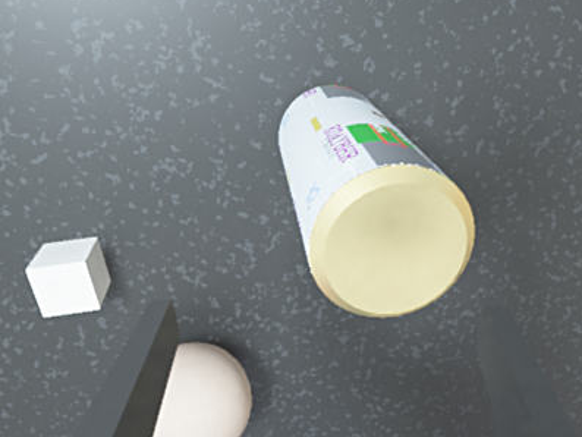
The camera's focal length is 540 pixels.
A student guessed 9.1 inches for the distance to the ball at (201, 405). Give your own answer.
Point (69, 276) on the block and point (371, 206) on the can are 7.1 inches apart.
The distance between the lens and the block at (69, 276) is 10.7 inches.
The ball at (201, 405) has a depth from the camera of 10.8 inches.
